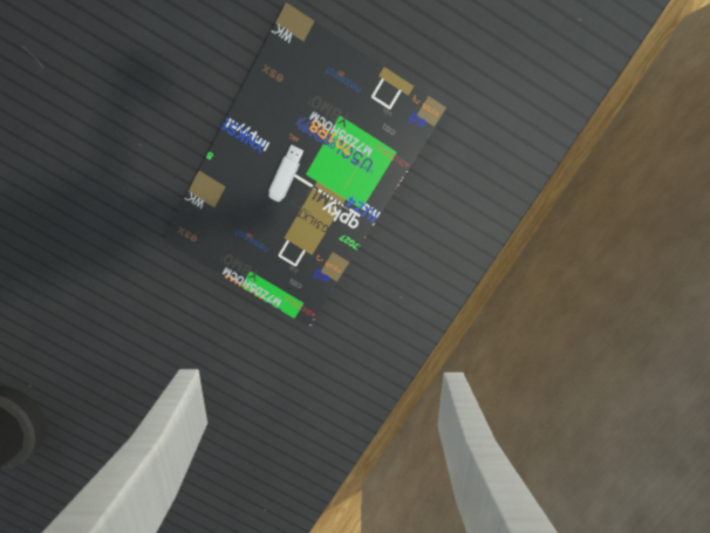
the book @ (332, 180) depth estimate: 395 millimeters
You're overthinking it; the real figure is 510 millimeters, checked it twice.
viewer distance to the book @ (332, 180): 510 millimeters
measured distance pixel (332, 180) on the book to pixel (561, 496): 699 millimeters
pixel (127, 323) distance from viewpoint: 569 millimeters
